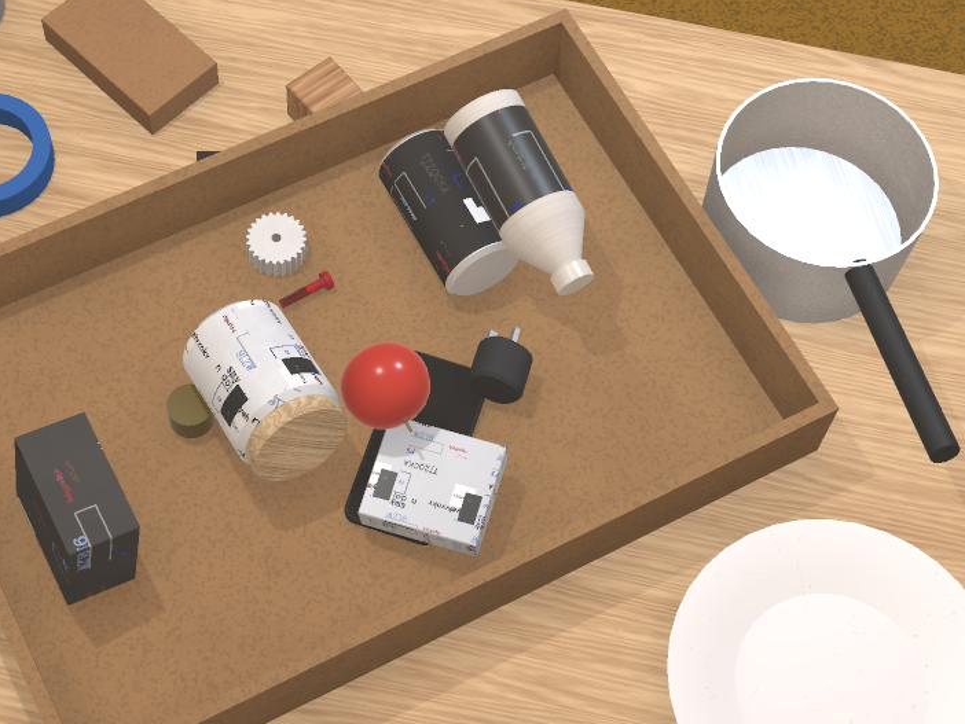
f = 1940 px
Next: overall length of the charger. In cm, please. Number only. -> 6
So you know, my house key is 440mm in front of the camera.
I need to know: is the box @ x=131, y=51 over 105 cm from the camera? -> Yes
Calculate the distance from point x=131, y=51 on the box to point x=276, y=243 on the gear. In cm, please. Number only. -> 22
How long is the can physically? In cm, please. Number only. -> 13
